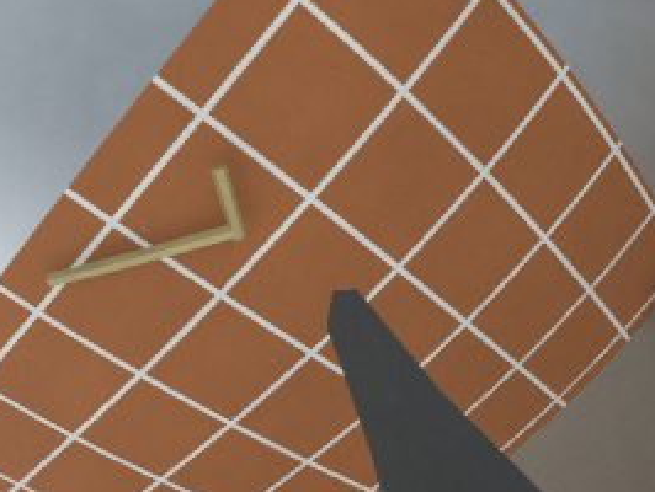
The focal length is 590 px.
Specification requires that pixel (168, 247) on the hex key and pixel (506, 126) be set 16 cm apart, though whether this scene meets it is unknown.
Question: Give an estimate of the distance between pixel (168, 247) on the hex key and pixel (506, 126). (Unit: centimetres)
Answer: ~12.9 cm

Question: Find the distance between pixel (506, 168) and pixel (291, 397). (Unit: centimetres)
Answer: ~12.5 cm

